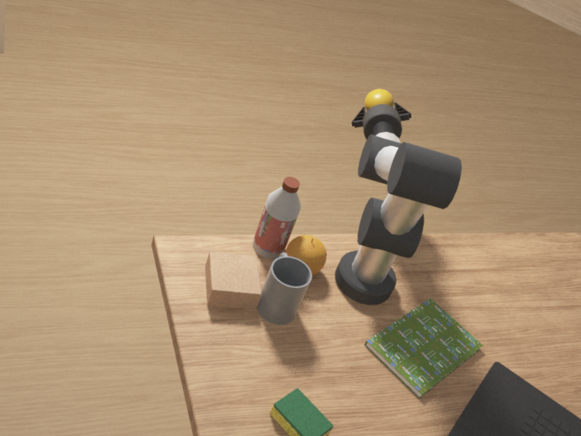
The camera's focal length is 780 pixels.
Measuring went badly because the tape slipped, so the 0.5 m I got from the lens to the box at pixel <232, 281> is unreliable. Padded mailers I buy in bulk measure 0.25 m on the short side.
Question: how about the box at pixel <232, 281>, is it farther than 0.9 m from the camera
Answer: Yep

